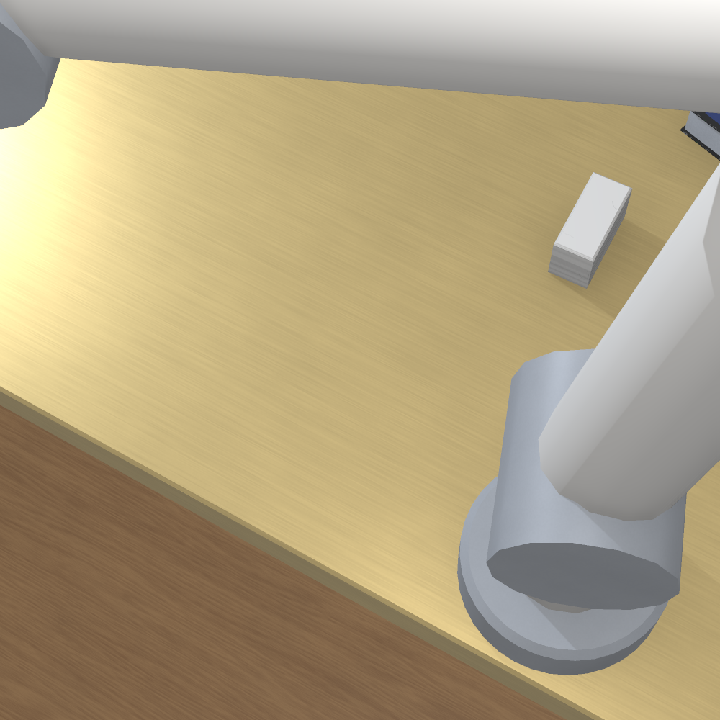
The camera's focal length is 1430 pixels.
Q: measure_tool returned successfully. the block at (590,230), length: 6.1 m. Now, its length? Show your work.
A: 6.1 m can't be right, so I'll go by the picture.
Depth ≈ 79.6 cm
Edges: (563, 278), (615, 180)
Apparent span = √((615 - 563)² + (278 - 180)²) = 111 px
Physical span = depth × apparent span / focal length = 79.6 × 111 / 1430 = 6.2 cm
